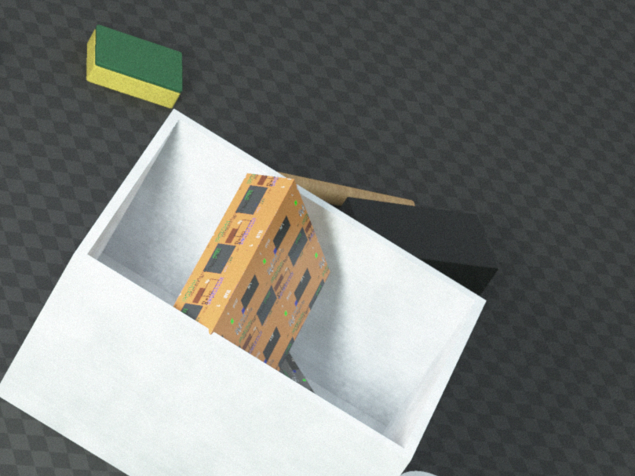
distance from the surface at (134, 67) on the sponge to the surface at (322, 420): 72 cm
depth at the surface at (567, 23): 416 cm
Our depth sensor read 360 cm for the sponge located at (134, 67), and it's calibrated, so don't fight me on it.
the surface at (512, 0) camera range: 414 cm
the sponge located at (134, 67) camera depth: 360 cm
